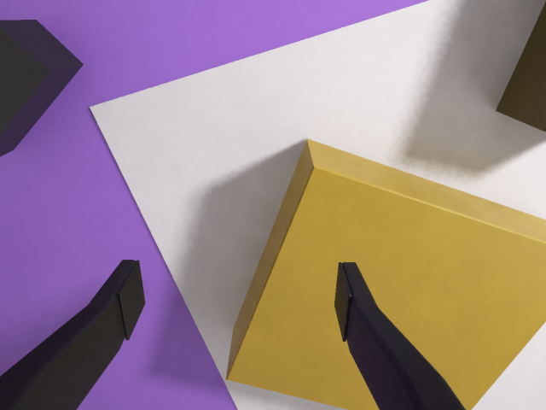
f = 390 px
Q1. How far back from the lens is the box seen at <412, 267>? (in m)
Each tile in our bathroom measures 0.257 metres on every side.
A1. ~0.193 metres

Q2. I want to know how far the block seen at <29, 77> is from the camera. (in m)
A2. ~0.168 metres

